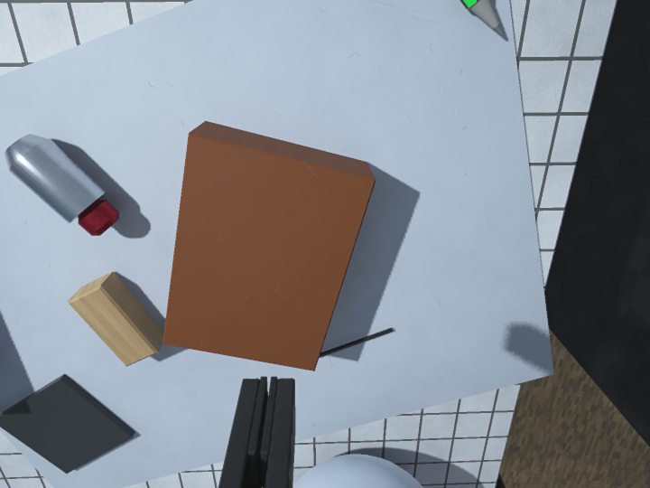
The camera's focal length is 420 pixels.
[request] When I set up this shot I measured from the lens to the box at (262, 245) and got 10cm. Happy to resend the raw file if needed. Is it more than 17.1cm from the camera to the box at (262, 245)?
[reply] no
